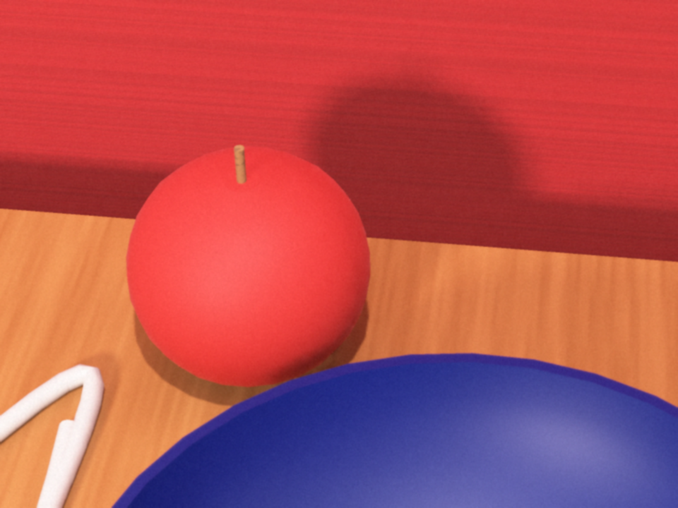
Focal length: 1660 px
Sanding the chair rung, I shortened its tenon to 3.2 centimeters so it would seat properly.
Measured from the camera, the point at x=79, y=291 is 46.5 centimeters away.
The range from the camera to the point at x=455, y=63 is 50.2 centimeters.
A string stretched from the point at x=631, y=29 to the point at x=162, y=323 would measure 17.1 centimeters.
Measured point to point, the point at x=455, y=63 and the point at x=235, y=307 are 13.9 centimeters apart.
